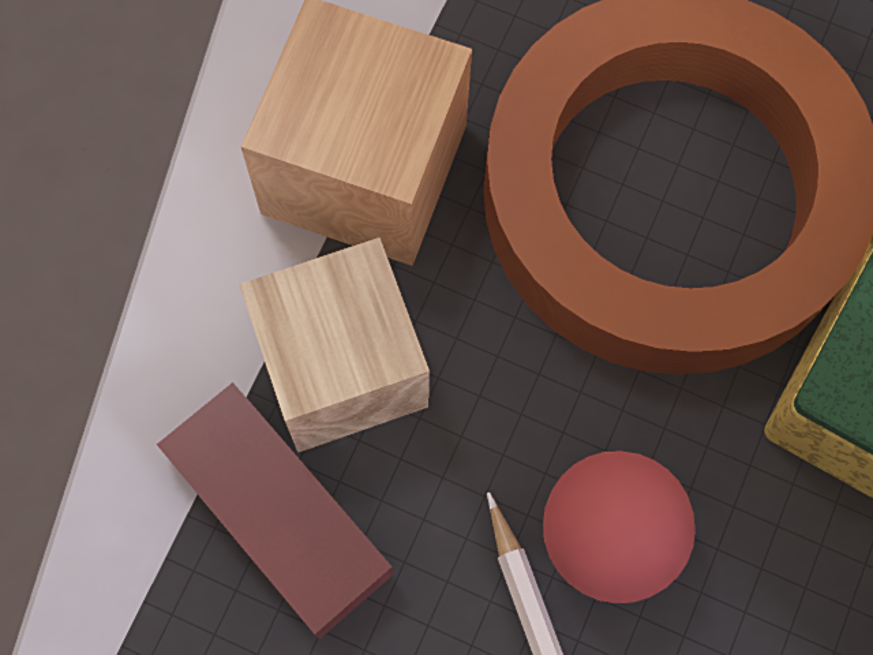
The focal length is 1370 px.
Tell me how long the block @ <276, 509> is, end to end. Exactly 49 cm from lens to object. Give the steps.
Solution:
Distance = 49.0 cm (from the question)
Endpoints: (195, 413), (357, 605)
Size in pixels = √((357 − 195)² + (605 − 413)²) = 251 px
Actual size = distance × size in pixels ÷ focal length = 49.0 × 251 ÷ 1370 = 9.0 cm
